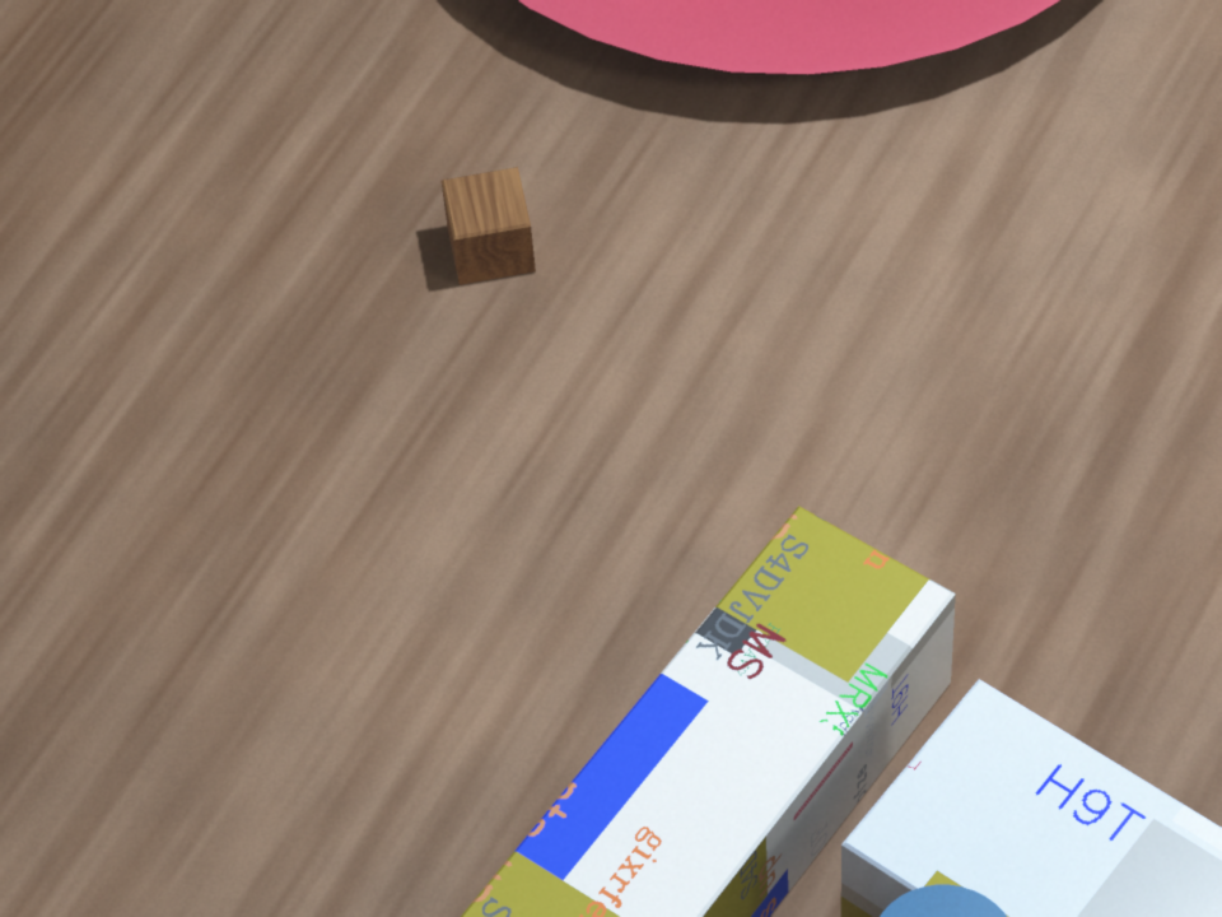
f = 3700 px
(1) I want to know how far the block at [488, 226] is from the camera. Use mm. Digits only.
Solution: 946
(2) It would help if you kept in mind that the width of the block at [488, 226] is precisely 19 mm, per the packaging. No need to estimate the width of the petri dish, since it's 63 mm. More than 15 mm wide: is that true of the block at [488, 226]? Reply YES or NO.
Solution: YES
